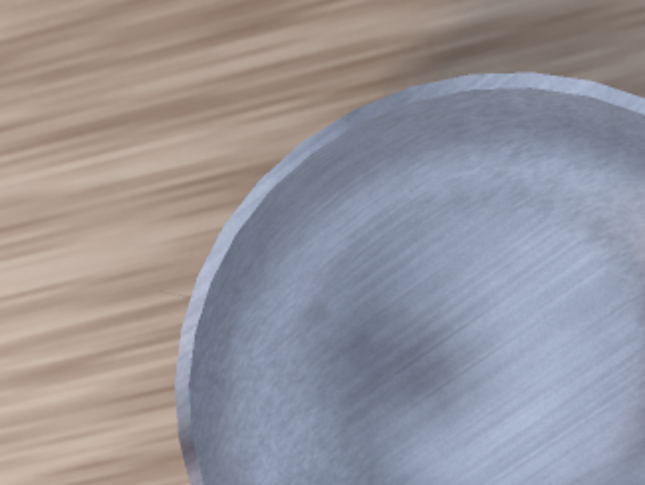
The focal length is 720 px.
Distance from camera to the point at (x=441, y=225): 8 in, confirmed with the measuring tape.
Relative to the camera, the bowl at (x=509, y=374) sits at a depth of 8 in.
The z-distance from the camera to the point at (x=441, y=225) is 8 in.
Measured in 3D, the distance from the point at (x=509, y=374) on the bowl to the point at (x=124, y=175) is 5 in.
